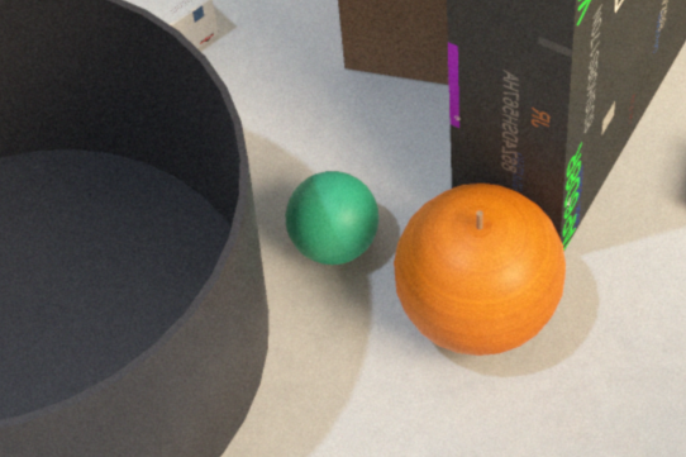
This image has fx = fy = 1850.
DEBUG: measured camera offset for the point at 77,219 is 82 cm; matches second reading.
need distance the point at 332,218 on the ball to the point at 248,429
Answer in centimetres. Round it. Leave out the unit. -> 9
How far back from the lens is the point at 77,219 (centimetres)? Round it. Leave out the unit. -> 82
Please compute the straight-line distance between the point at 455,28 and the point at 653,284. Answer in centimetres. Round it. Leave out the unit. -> 16
